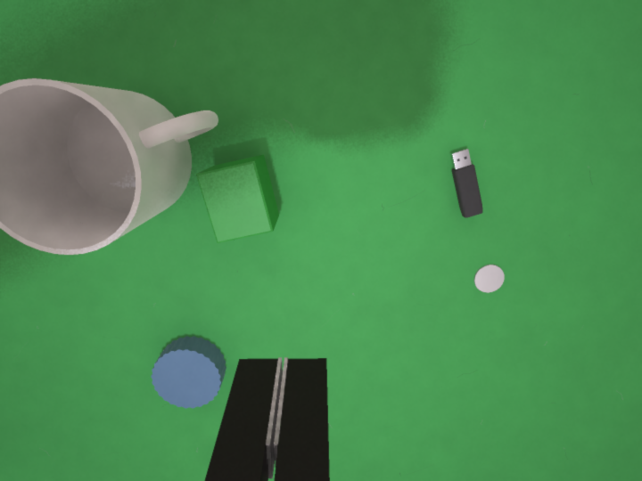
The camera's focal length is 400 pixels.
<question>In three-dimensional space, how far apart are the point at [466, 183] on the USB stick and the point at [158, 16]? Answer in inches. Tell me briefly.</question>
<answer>About 9.6 inches, straight-line.</answer>
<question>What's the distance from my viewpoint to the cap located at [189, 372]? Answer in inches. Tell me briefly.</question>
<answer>Maybe 12.8 inches.</answer>
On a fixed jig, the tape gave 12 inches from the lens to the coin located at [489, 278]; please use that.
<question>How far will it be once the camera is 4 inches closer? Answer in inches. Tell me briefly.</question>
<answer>That would be 8 inches.</answer>
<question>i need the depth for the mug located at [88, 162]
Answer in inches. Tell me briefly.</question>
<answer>10.8 inches from the camera.</answer>
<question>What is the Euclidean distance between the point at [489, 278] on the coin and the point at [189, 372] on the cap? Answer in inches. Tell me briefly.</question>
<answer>I get 9.5 inches.</answer>
